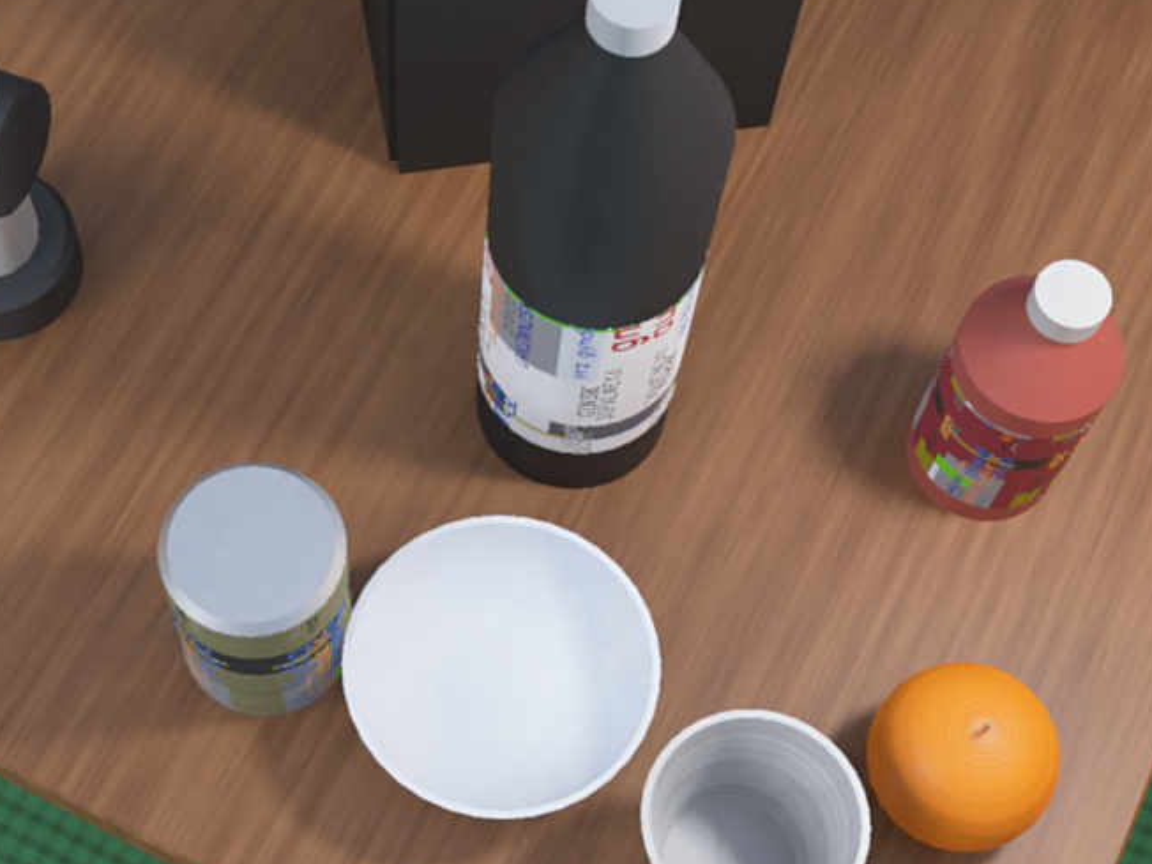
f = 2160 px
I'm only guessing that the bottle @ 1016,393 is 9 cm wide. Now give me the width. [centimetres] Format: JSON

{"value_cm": 6.5}

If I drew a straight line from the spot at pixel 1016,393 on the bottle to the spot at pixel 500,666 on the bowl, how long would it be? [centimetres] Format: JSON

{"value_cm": 24.6}

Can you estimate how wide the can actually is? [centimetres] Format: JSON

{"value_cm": 7}

